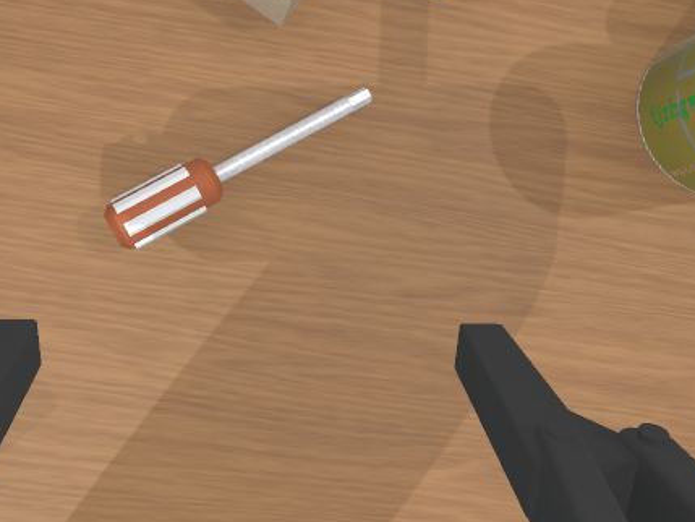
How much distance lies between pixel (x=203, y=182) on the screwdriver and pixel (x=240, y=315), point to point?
~5.8cm.
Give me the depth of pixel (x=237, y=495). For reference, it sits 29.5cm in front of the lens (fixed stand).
29.5cm.
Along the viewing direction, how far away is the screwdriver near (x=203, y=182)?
~28cm.
